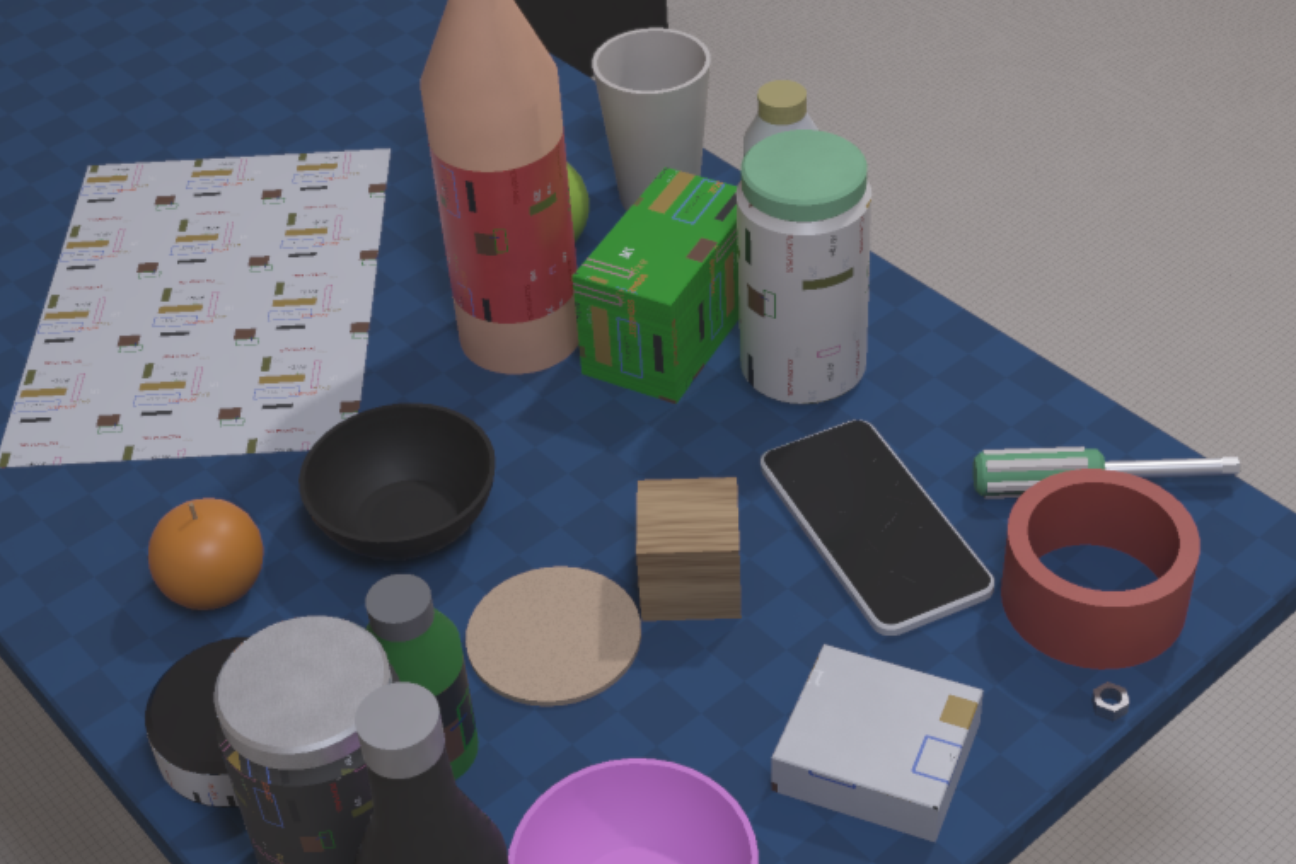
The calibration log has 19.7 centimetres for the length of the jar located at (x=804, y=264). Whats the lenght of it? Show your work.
Actual size ≈ 19.7 cm (as stated)
So the length is 19.7 cm.
